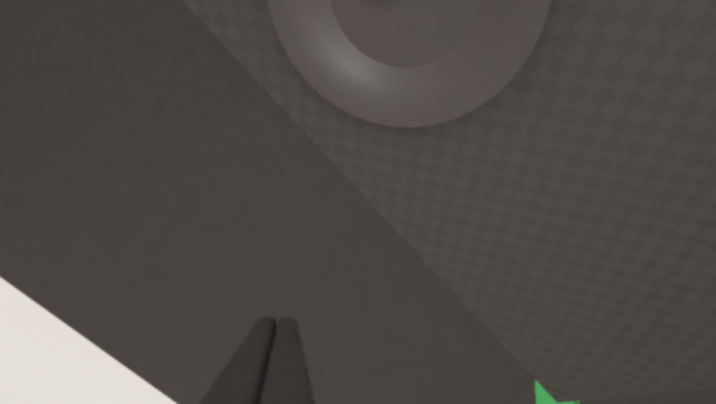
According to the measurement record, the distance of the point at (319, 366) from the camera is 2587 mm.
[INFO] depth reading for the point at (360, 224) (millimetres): 1725
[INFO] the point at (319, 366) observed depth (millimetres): 2587
